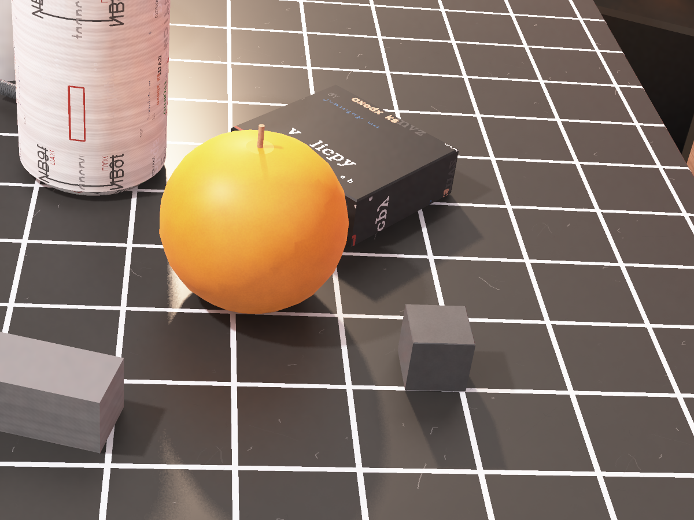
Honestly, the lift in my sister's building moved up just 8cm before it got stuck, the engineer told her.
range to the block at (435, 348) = 51cm
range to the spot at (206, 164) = 52cm
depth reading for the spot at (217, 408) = 51cm
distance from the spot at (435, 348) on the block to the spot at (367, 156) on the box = 14cm
